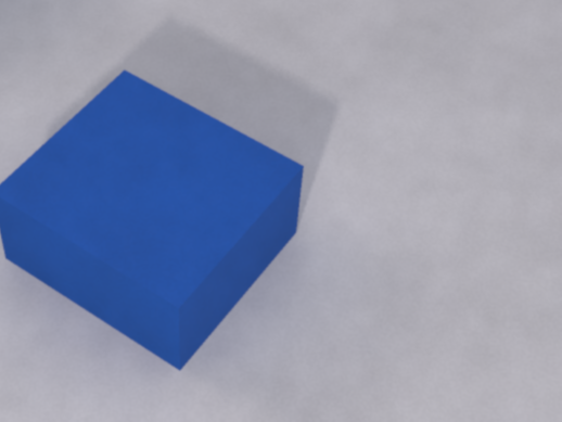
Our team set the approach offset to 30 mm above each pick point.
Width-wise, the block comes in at 68 mm.
